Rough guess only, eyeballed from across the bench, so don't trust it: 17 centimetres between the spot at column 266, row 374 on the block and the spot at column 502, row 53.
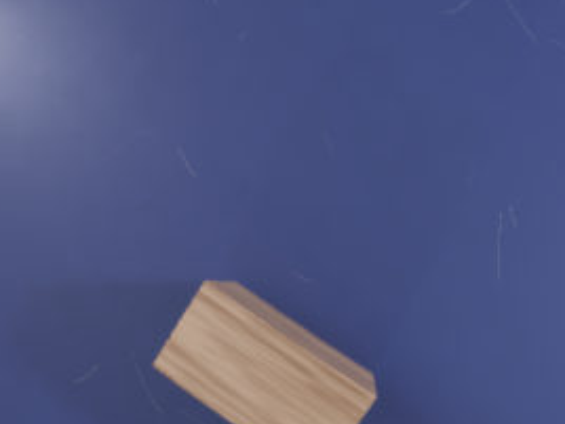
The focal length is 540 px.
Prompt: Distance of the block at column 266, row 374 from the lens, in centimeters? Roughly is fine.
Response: approx. 20 centimetres

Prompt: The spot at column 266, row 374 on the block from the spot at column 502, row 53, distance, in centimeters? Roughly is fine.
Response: approx. 20 centimetres

